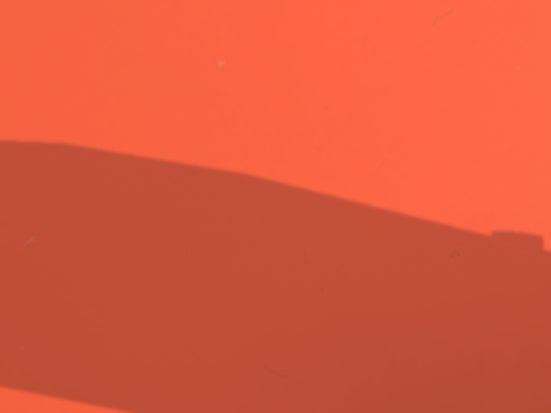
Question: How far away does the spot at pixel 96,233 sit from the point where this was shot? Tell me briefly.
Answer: Its depth is about 13.7 centimetres.

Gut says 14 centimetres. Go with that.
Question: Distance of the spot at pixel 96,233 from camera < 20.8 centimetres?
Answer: yes

